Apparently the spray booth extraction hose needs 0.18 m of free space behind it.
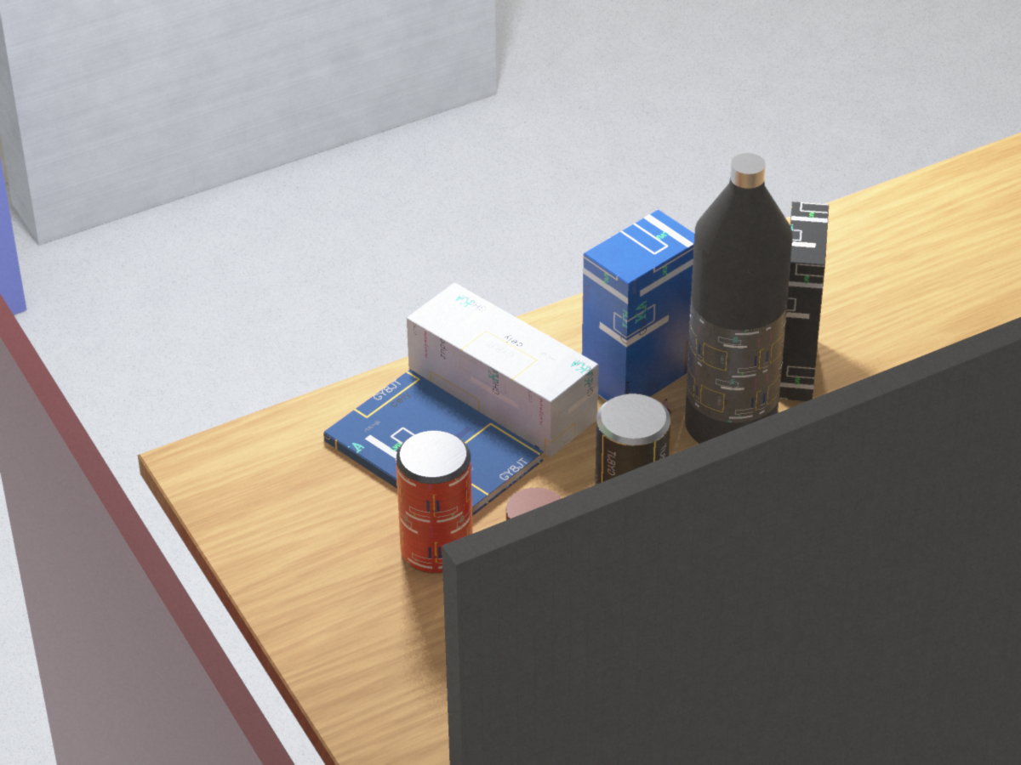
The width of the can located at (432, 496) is 0.06 m.
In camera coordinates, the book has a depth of 2.51 m.
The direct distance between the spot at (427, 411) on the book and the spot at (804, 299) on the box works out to 0.37 m.
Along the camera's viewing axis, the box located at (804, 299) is 2.44 m out.
